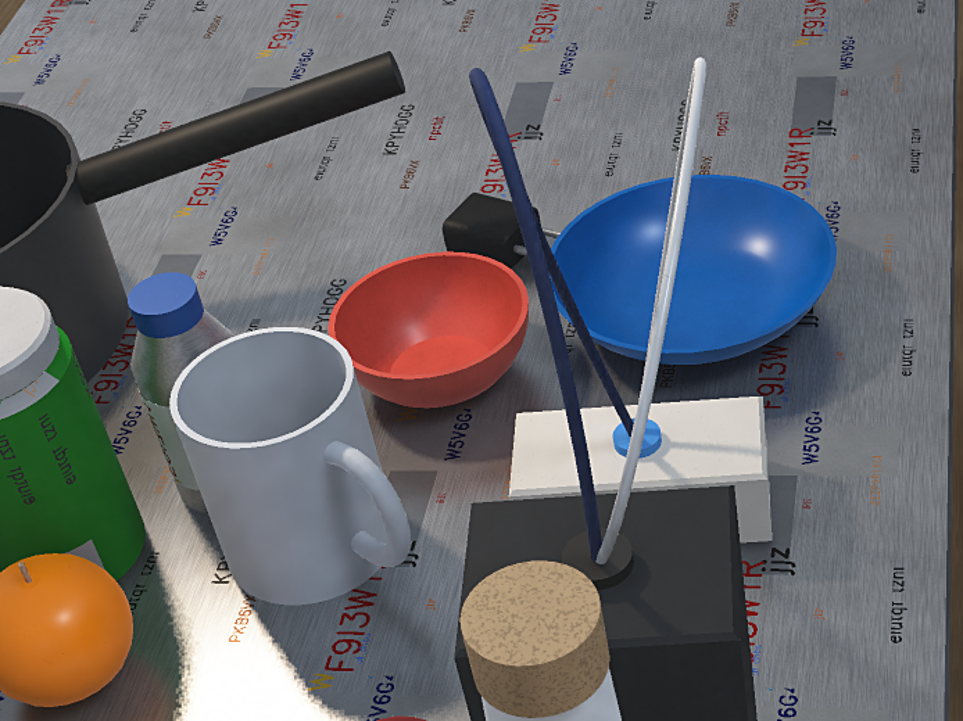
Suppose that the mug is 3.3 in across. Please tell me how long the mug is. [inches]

5.3 in

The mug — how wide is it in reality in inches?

3.3 in

